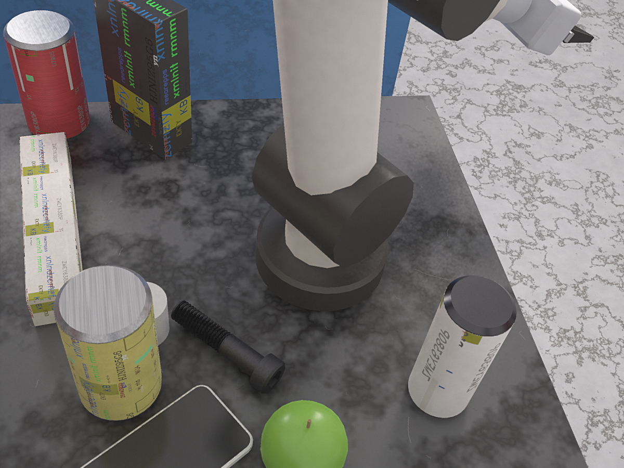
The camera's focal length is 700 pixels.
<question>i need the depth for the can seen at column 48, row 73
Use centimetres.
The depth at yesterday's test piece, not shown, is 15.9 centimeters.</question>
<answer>around 68.4 centimeters</answer>
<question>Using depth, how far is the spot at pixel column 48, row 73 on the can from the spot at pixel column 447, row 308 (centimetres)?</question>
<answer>around 45.4 centimeters</answer>
